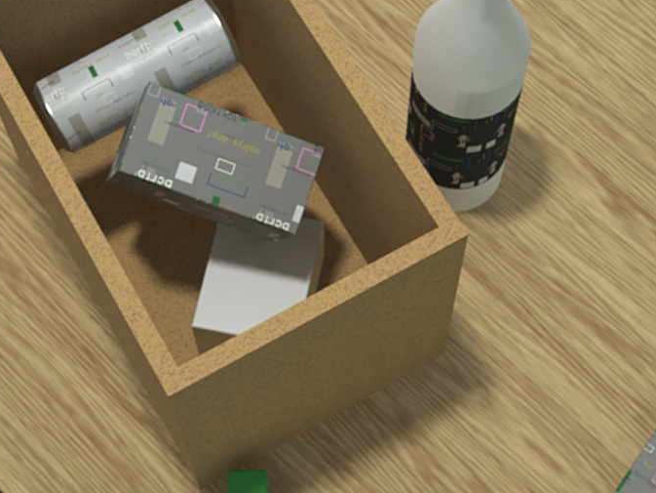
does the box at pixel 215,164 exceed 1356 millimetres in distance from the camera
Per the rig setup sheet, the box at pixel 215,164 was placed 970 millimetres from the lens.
No.
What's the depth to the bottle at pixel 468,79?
956 millimetres.
